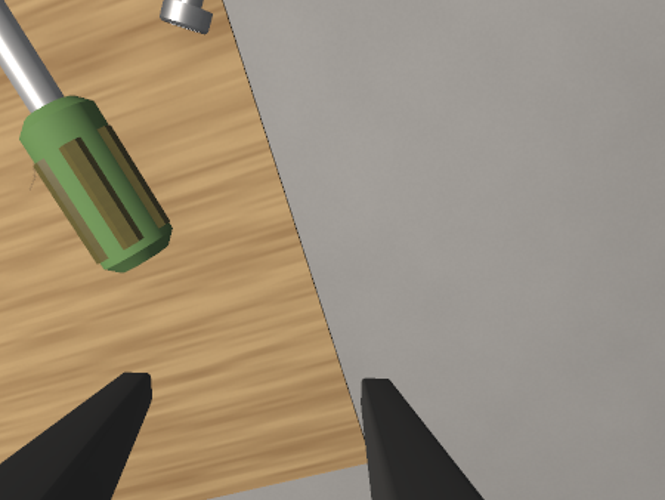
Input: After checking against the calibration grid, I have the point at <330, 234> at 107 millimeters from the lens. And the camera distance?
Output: 107 millimeters from the camera.
